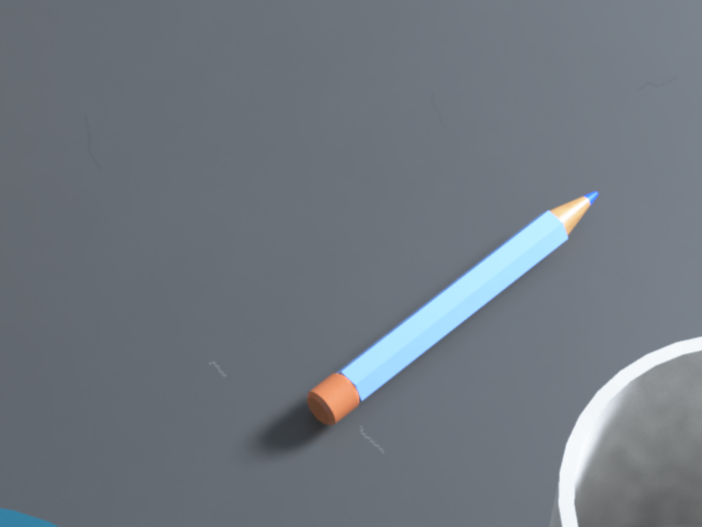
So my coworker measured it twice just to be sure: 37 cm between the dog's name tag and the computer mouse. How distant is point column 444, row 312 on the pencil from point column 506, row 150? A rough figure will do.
about 6 cm
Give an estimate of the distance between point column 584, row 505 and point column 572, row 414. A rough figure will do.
about 6 cm
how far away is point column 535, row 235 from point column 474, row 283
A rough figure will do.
about 2 cm
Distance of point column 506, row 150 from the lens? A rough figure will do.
about 63 cm
